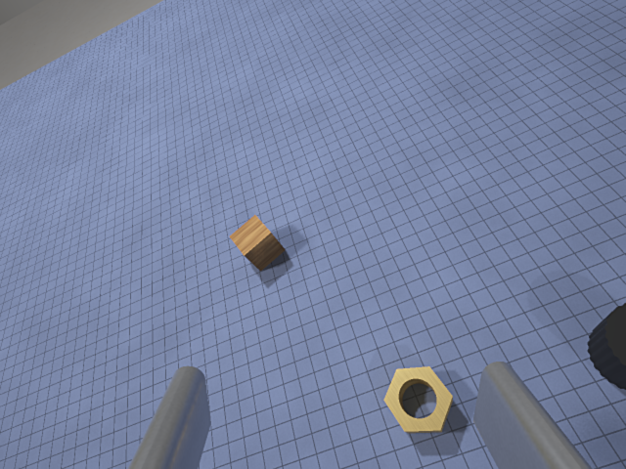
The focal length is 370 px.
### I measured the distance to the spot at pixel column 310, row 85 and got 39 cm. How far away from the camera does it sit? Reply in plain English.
39 cm, going by the figure you gave.

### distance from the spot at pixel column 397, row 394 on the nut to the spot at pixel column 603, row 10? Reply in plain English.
Straight line: 35.6 cm.

